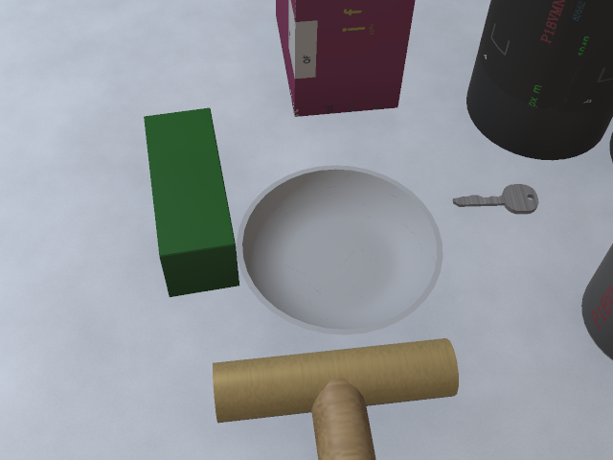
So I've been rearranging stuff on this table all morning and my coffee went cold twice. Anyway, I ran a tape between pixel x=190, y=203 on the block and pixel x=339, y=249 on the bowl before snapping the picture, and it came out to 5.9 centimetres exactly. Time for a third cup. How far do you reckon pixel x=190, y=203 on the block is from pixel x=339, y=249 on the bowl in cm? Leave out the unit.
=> 5.9
